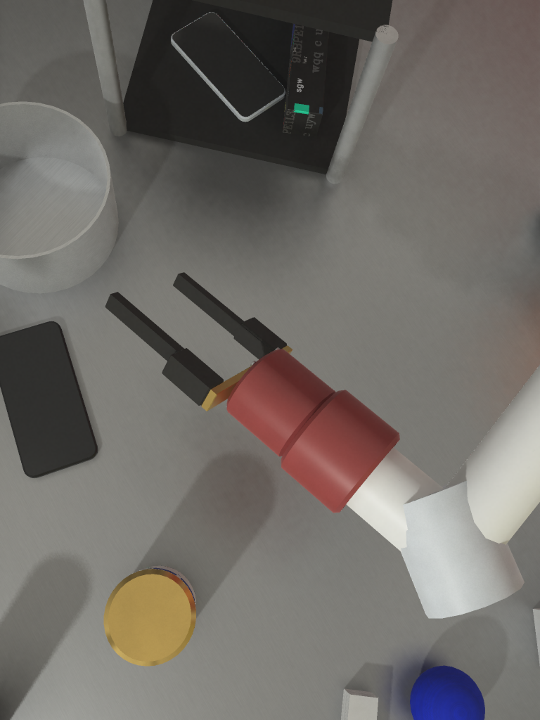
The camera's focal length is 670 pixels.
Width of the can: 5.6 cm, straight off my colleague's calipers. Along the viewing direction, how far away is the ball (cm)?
45.6 cm
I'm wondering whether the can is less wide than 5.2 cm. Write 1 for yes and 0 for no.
0
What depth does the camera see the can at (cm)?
41.6 cm
